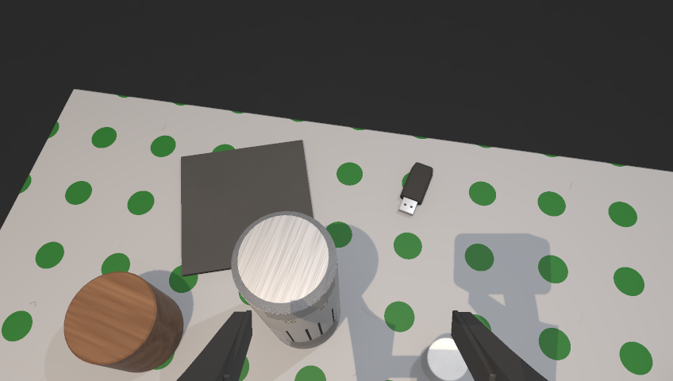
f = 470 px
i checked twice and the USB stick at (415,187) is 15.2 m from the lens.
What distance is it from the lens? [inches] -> Roughly 15.2 inches. The 15.2 m figure must have the wrong number or unit.
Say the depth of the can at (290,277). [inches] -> Roughly 8.9 inches.
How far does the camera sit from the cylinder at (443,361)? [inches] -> Roughly 12.1 inches.
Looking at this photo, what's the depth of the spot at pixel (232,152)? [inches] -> Roughly 16.1 inches.
